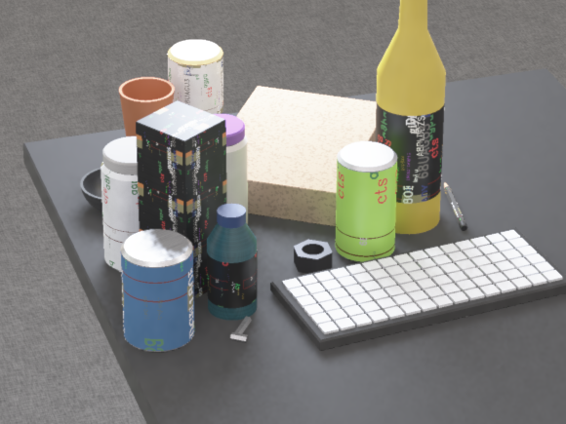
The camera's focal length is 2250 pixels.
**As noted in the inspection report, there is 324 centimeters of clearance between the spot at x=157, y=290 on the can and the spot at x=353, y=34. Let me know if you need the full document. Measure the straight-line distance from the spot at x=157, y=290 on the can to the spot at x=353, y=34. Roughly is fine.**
324 centimeters

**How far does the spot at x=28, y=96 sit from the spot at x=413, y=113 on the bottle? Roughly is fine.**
275 centimeters

